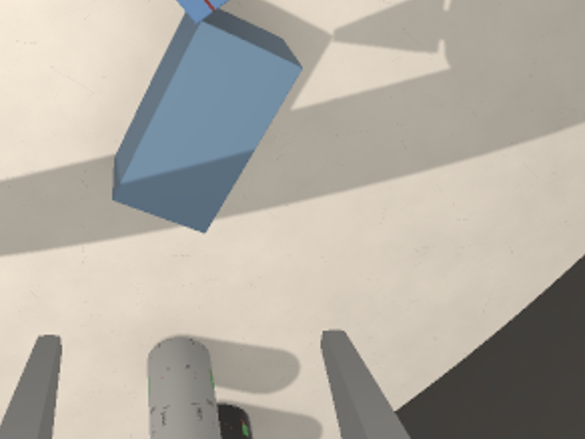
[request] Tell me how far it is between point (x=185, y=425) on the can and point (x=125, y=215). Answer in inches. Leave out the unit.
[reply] 6.1
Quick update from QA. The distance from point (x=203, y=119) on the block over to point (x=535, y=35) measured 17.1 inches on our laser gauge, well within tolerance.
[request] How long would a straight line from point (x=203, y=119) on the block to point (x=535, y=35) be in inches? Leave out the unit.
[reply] 17.1
